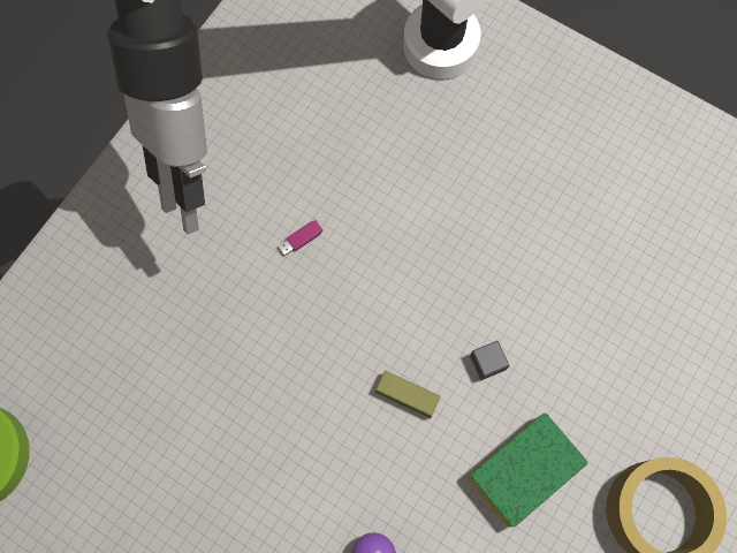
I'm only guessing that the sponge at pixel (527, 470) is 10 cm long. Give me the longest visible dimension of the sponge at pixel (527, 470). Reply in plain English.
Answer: Probably 9.9 cm.
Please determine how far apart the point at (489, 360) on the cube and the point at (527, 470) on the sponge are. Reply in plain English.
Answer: roughly 11.3 cm
